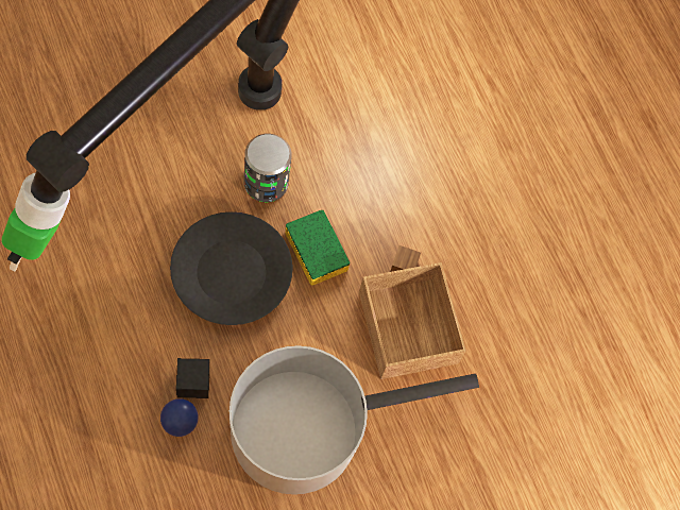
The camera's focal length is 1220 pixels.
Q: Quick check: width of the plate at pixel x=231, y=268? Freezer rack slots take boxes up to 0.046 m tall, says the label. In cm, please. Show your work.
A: Distance: about 194.3 cm
Edge pixels: (170, 268), (291, 268)
Size in the image = 291 - 170 = 121 px
Real size = distance * size in the image / focal length = 194.3 * 121 / 1220 = 19.3 cm
